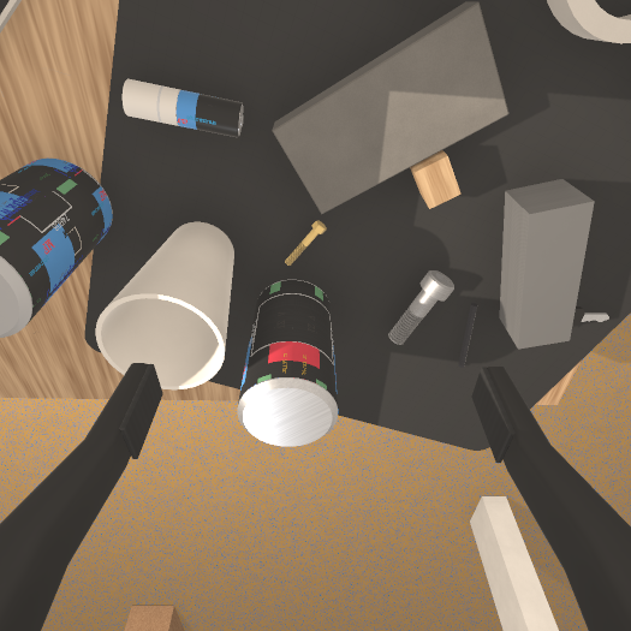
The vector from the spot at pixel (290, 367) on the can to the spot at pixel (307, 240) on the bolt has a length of 108 mm.
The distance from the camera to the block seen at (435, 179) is 276 mm.
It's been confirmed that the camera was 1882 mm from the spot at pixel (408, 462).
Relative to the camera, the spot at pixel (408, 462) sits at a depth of 1882 mm.
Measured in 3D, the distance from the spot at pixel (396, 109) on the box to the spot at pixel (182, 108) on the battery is 136 mm.
